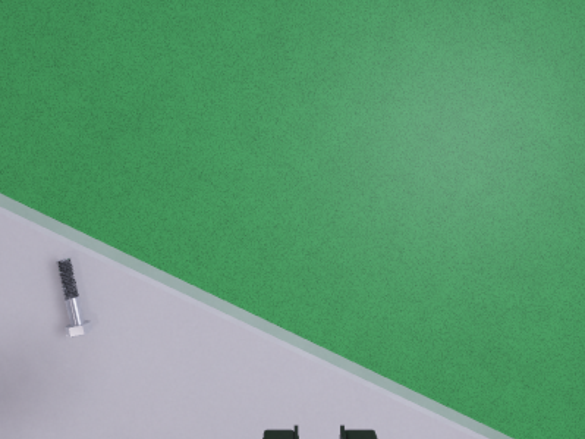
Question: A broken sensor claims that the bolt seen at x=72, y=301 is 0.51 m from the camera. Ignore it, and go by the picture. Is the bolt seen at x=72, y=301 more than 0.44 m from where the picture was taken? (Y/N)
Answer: N

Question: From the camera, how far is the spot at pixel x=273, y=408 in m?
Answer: It's 0.271 m away.

